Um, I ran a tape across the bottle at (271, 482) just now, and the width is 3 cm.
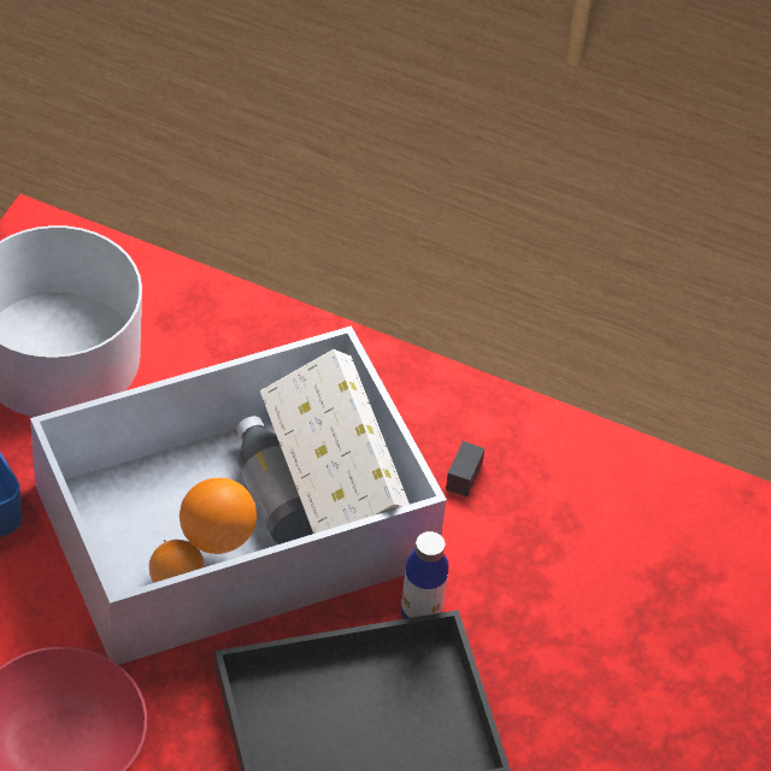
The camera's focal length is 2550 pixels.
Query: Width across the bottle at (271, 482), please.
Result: 3 cm
